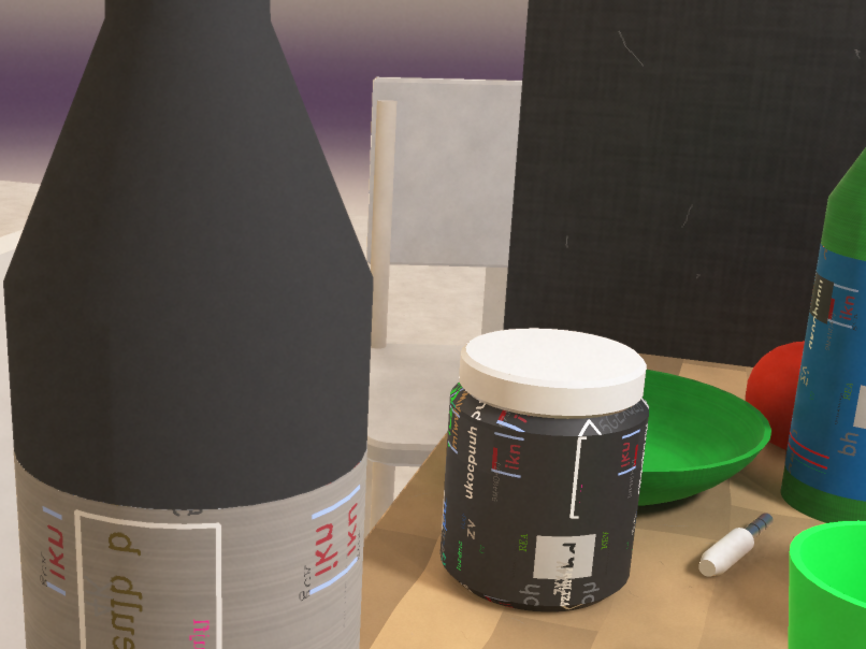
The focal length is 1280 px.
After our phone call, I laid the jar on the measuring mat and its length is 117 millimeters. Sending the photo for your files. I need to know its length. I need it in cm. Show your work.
True span = 11.7 cm (your figure)
No estimate is needed, so the answer is 11.7 cm.
